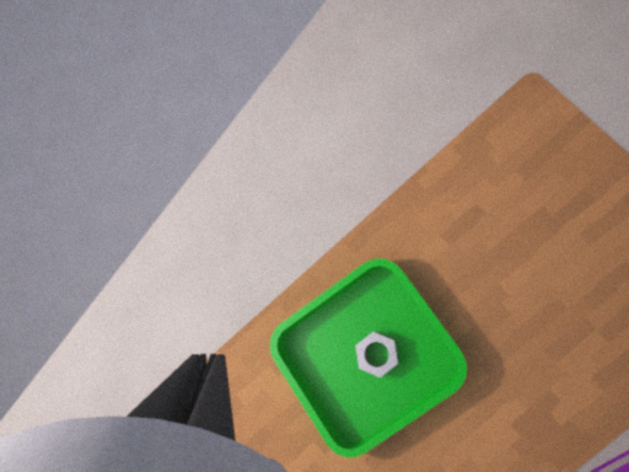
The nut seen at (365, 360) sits 36 cm from the camera.
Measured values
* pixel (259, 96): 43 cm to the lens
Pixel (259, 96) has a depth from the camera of 43 cm.
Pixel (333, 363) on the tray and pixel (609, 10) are 31 cm apart.
